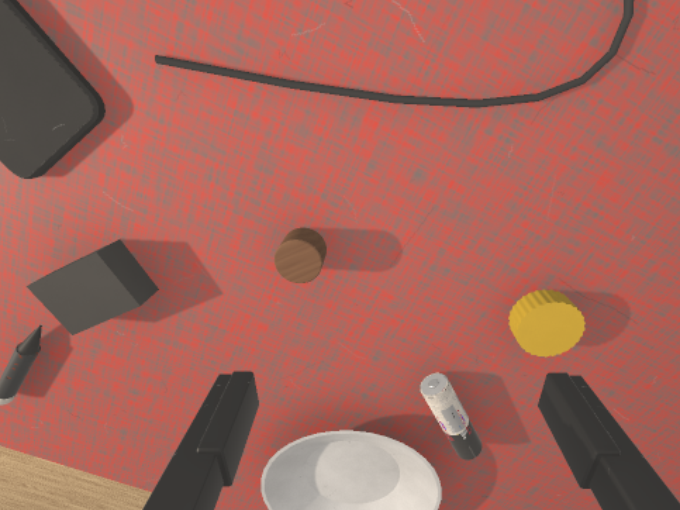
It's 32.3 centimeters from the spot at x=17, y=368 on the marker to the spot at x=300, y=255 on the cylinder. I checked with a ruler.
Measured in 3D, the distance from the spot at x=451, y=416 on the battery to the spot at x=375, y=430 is 9.7 centimeters.
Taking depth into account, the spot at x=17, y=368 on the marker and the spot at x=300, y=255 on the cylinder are 32.3 centimeters apart.
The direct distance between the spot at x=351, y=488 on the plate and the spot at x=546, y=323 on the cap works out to 30.8 centimeters.
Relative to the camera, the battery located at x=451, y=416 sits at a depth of 34.1 centimeters.
